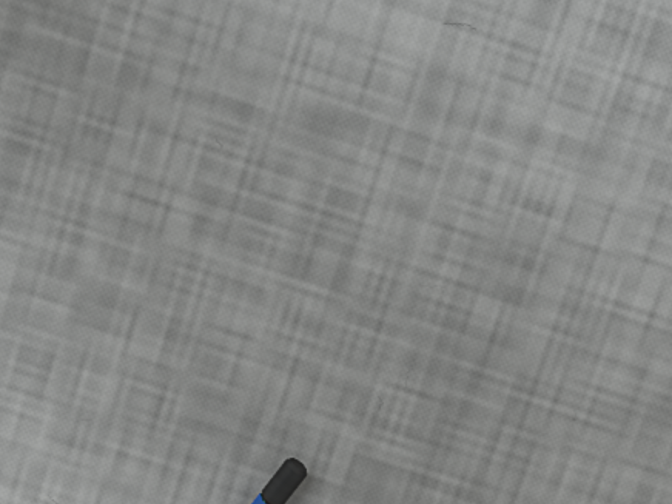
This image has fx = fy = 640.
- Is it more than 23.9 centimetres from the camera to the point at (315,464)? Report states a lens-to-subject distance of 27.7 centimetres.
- yes
